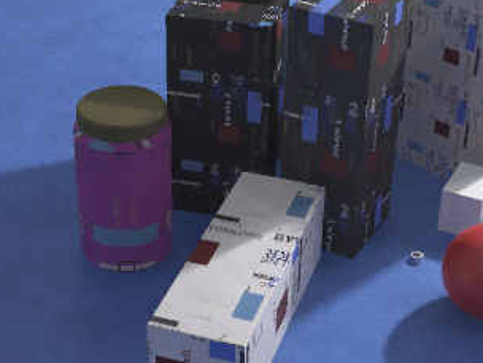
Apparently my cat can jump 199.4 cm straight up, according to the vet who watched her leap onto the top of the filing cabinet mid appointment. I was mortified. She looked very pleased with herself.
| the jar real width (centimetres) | 7.3 |
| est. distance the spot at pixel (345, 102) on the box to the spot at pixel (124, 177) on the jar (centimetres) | 17.8 |
